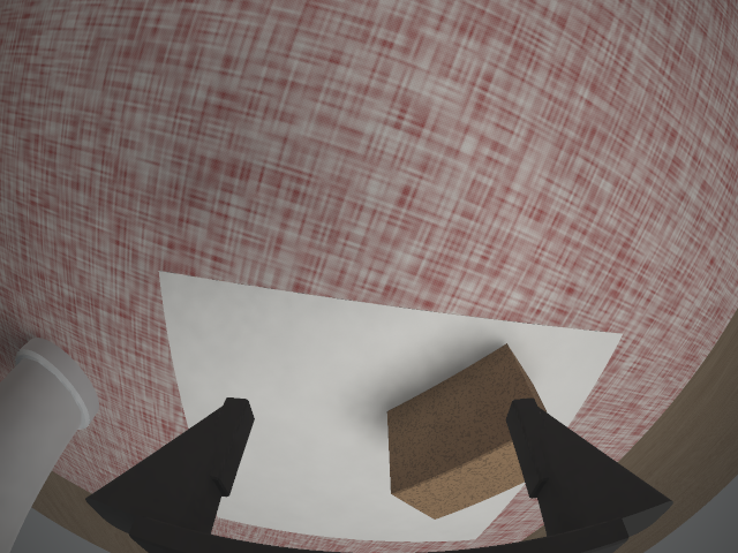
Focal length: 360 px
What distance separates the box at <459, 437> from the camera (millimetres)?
171

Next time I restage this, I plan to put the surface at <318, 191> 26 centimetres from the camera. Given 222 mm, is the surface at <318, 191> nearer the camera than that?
Yes

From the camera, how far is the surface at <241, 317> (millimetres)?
194

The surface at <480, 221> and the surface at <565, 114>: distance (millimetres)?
70

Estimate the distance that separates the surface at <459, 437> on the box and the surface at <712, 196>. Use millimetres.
224

